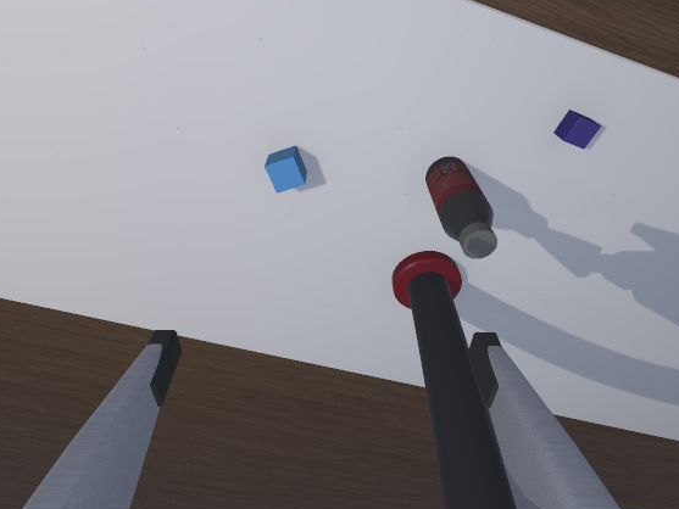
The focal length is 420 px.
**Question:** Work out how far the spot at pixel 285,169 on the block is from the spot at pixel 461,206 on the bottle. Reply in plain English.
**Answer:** The distance from the spot at pixel 285,169 on the block to the spot at pixel 461,206 on the bottle is 183 millimeters.

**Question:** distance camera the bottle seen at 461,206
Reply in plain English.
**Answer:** The bottle seen at 461,206 sits 381 millimeters from the camera.

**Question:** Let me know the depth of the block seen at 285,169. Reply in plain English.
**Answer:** The camera sees the block seen at 285,169 at a depth of 438 millimeters.

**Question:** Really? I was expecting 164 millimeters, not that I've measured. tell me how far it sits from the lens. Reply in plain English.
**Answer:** In camera coordinates, the block seen at 285,169 has a depth of 438 millimeters.

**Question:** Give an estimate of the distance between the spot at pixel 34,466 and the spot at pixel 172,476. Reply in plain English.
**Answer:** Going straight from the spot at pixel 34,466 to the spot at pixel 172,476 covers 709 millimeters.

